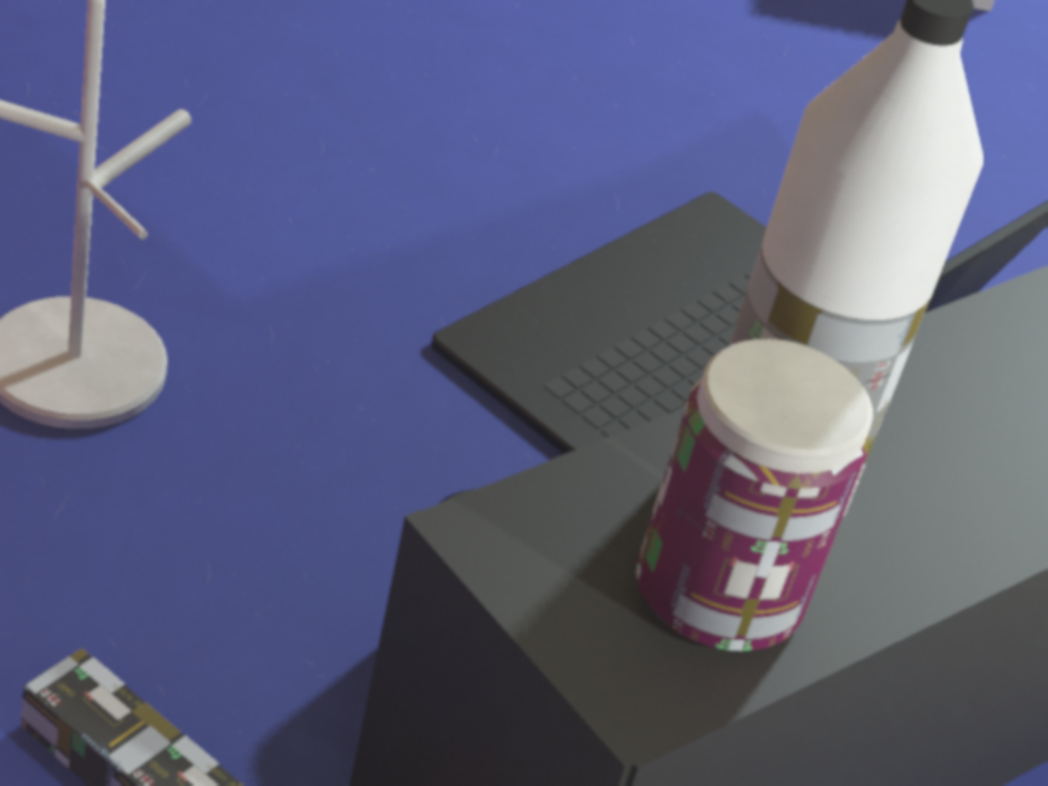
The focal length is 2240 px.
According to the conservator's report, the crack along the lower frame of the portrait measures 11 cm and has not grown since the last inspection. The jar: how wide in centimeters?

about 8.5 cm

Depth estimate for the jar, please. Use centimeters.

about 105.6 cm

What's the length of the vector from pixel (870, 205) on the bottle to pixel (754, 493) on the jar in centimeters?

about 14.6 cm

